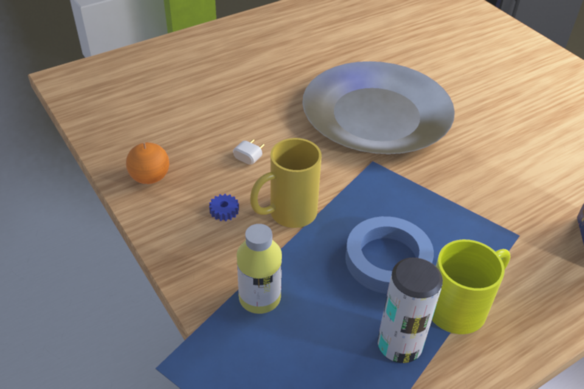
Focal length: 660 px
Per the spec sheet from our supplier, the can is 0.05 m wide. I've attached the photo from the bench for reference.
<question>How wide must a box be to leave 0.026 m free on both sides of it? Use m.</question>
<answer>0.102 m</answer>
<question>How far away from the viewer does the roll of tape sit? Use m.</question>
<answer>0.867 m</answer>
